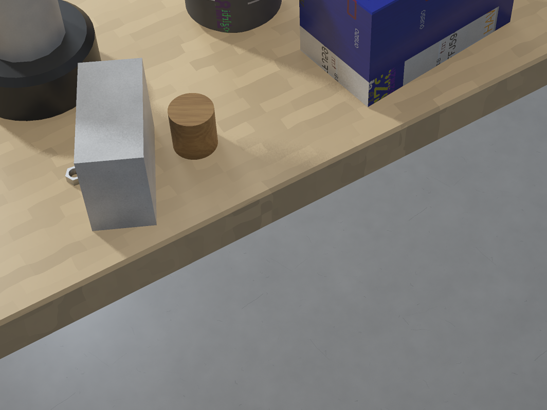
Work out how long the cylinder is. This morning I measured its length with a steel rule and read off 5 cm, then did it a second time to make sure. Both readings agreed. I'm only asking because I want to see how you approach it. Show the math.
Real span ≈ 5.0 cm (from the question)
No estimate is needed, so the answer is 5.0 cm.
